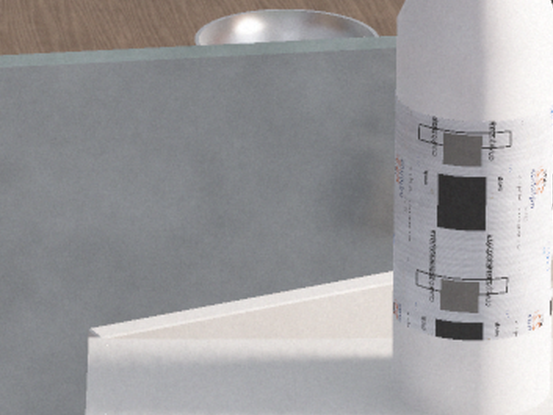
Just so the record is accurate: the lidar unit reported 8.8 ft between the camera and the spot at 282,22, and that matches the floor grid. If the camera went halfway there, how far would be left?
4.4 ft
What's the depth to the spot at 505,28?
5.7 ft
